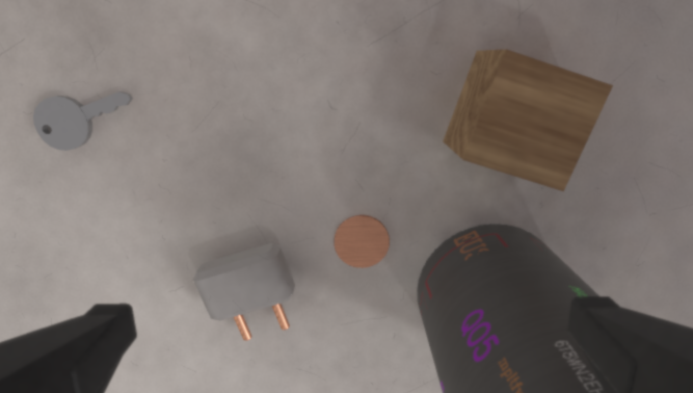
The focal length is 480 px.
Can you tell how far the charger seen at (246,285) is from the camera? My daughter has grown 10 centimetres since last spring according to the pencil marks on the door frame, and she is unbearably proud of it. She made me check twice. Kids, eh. 21 centimetres
